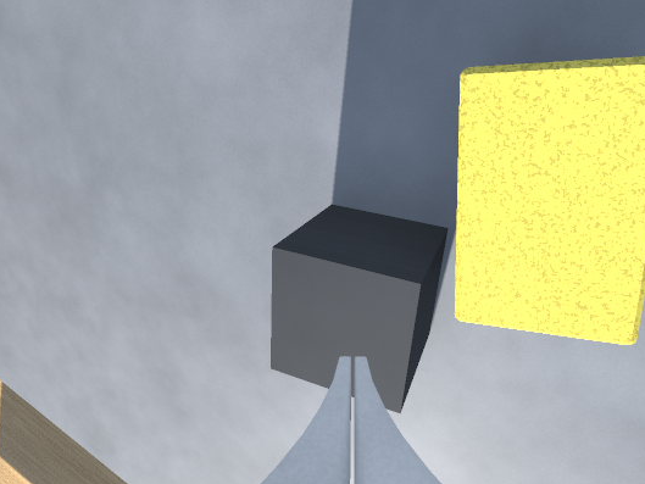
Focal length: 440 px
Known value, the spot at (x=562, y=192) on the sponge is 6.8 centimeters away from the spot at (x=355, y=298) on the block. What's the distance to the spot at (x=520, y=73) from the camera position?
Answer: 11 centimeters
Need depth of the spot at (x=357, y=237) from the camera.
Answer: 15.8 centimeters
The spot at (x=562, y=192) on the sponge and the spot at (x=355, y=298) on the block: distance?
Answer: 6.8 centimeters
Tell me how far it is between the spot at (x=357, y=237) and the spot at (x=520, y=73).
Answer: 7.5 centimeters
